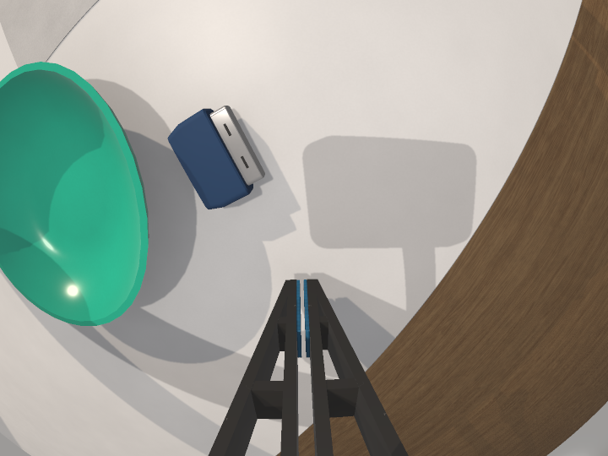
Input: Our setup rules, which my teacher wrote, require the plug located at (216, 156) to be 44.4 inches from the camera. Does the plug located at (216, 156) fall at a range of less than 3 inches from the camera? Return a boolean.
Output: false
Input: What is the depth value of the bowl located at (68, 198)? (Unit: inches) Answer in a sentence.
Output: The z-distance from the camera to the bowl located at (68, 198) is 4.5 inches.
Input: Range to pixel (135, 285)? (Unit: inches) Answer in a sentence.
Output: The camera depth at pixel (135, 285) is 4 inches.
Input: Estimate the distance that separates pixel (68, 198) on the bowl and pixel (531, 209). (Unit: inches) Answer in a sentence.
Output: The direct distance between pixel (68, 198) on the bowl and pixel (531, 209) works out to 52.7 inches.
